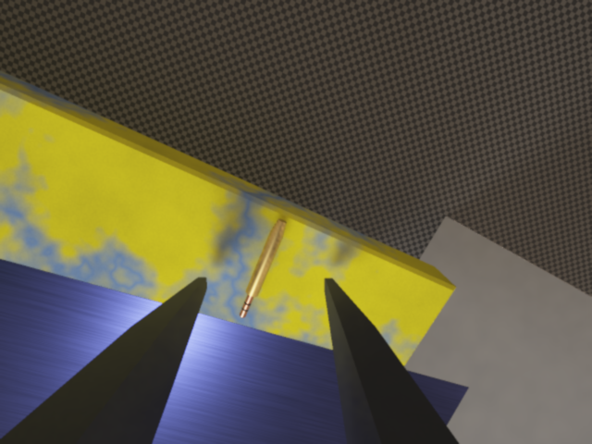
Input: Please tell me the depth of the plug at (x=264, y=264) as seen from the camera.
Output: 152 mm
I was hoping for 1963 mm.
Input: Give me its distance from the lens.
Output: 152 mm
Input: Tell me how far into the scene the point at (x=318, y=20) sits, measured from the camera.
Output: 684 mm
